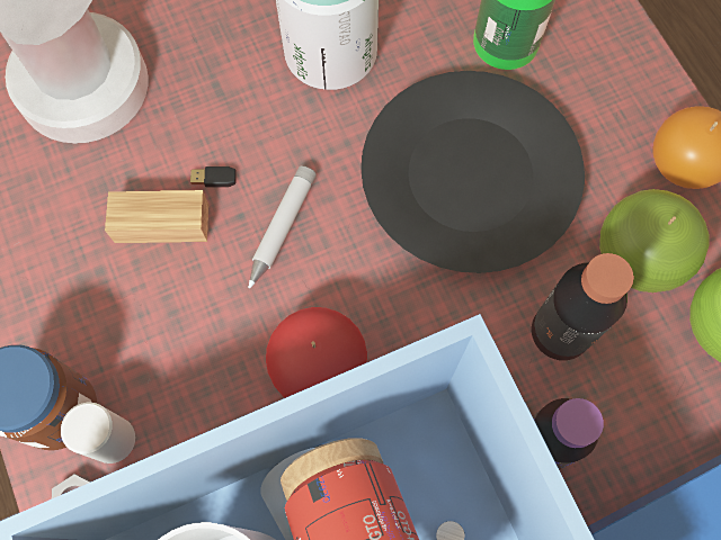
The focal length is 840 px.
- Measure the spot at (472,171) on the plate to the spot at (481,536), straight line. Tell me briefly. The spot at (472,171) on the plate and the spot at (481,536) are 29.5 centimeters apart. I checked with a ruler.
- It's 29.5 centimeters.
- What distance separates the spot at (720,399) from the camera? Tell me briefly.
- 65.2 centimeters from the camera.
